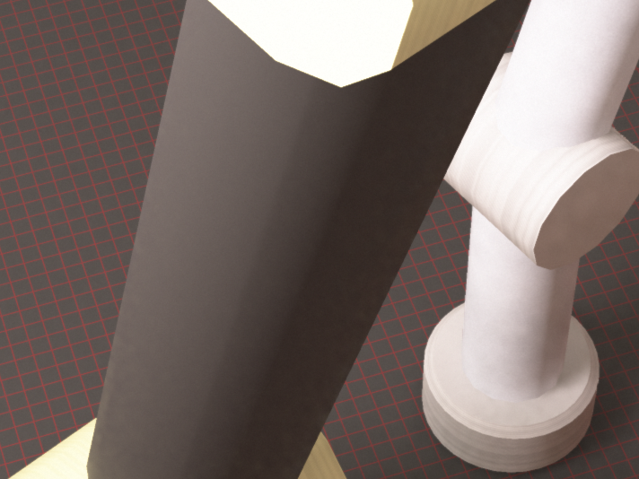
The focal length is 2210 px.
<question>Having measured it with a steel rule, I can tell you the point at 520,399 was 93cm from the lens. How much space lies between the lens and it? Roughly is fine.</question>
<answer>The depth is 93cm.</answer>
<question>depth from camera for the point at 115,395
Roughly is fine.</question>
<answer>Depth: 66cm.</answer>
